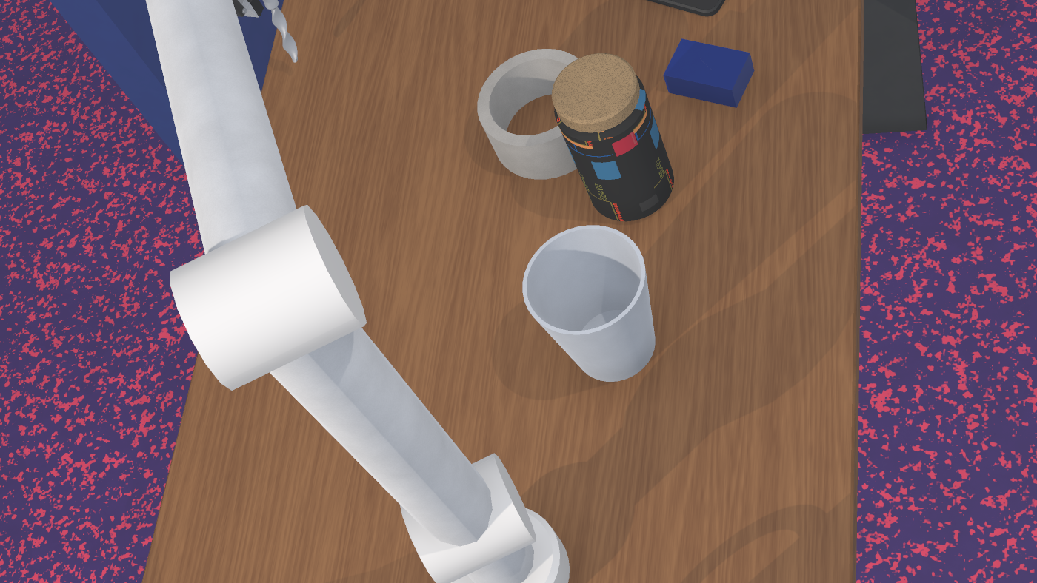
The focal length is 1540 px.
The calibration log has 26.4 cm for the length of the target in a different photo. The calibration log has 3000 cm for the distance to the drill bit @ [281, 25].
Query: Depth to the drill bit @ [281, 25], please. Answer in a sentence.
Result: It looks closer to 133.8 cm, so I'd double-check that 3000 cm.
